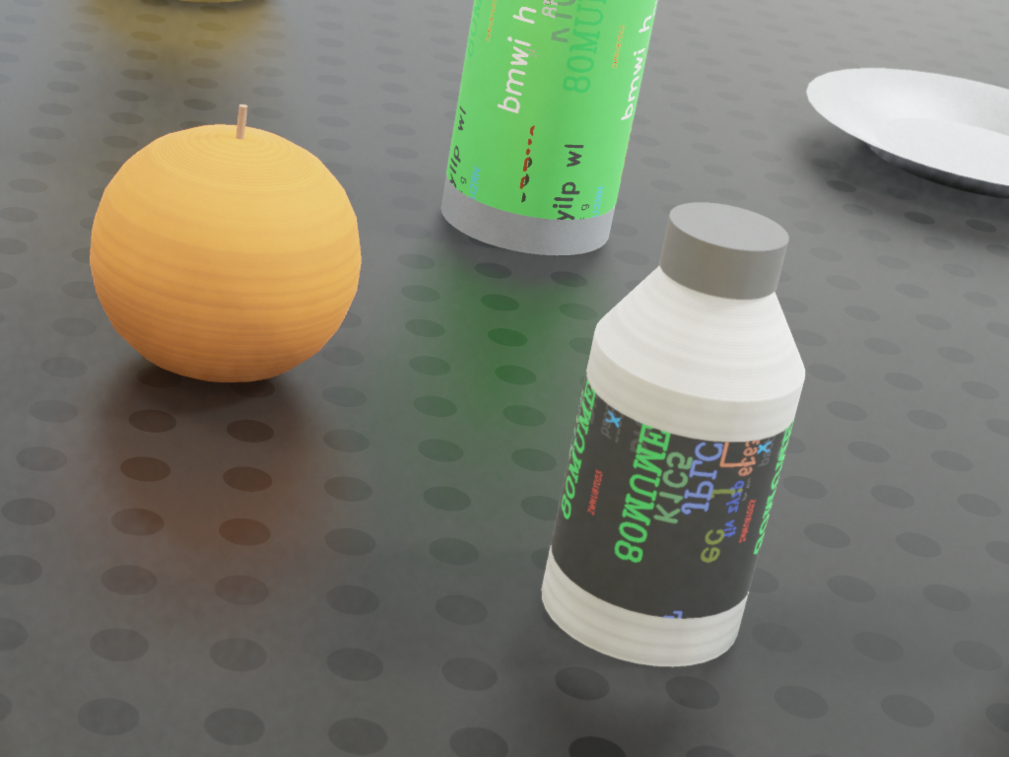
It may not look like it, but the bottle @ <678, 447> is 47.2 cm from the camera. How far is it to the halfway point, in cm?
23.6
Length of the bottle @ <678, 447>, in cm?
12
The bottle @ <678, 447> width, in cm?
5.3
